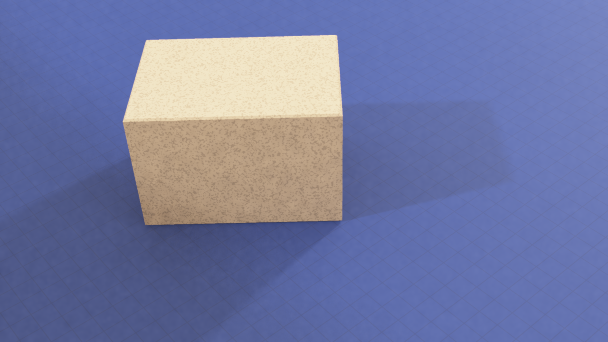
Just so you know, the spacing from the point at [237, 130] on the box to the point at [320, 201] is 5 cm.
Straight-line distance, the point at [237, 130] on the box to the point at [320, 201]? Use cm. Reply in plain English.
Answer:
Between the point at [237, 130] on the box and the point at [320, 201], the distance is 5 cm.
